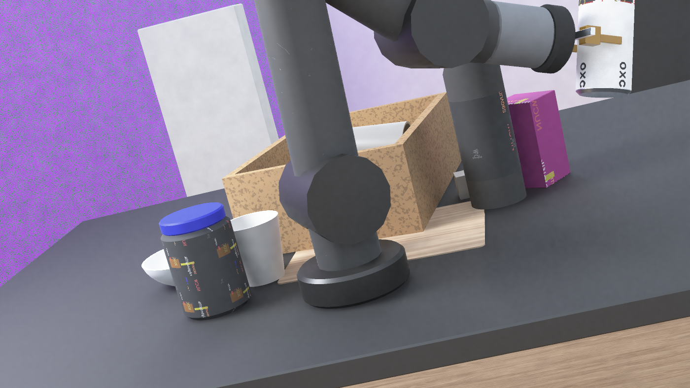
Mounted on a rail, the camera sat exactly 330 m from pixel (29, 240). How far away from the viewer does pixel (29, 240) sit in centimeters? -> About 333.4 centimeters, going by the photo. Is 330 m a typo?
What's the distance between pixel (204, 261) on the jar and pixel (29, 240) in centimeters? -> 256.7 centimeters
